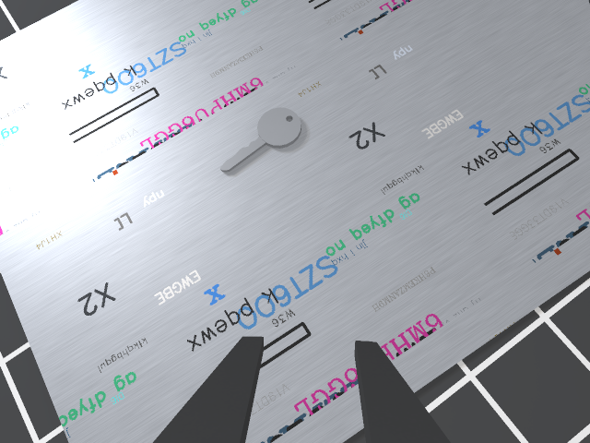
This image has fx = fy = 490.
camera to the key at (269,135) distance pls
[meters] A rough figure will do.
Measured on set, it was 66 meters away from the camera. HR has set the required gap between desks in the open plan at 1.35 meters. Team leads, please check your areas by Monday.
Roughly 0.28 meters. The 66 meters figure must have the wrong number or unit.
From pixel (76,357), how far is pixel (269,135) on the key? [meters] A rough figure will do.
0.15 meters
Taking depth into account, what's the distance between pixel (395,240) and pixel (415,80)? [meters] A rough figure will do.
0.1 meters
